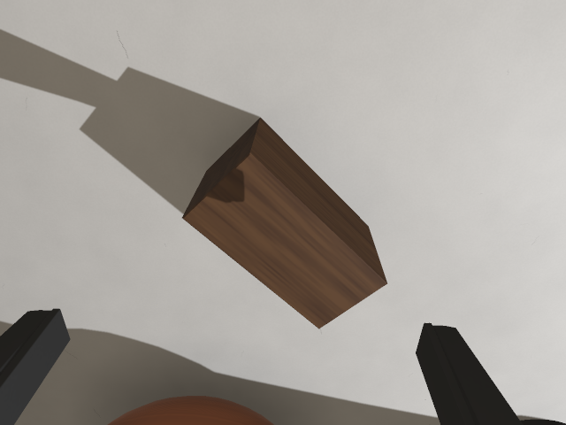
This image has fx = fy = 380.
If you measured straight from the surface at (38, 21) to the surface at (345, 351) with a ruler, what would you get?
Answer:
around 22.2 centimeters
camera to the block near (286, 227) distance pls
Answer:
around 13.8 centimeters
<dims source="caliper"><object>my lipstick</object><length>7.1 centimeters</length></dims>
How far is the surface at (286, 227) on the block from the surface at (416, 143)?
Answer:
around 7.3 centimeters
